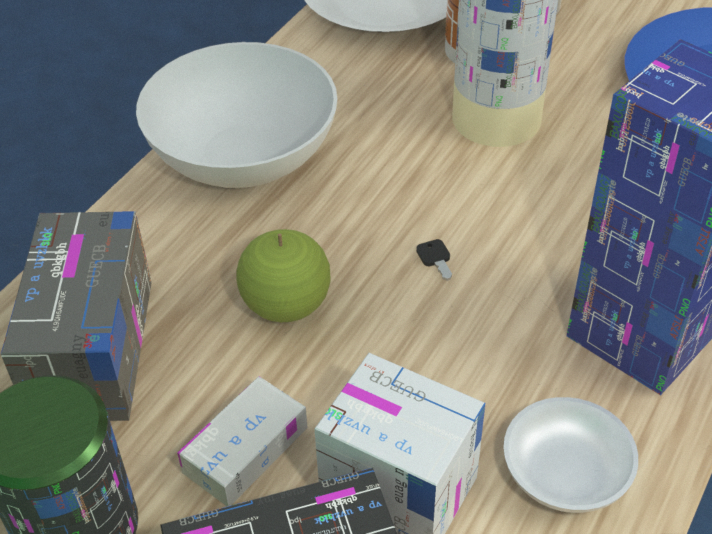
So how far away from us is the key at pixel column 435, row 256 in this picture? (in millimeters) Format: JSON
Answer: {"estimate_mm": 810}
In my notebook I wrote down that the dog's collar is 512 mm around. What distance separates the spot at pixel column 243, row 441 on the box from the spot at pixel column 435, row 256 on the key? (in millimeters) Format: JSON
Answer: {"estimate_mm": 221}
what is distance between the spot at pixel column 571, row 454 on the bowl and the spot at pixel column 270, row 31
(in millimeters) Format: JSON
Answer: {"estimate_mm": 1667}
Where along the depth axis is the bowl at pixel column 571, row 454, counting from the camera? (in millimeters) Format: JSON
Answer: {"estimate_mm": 688}
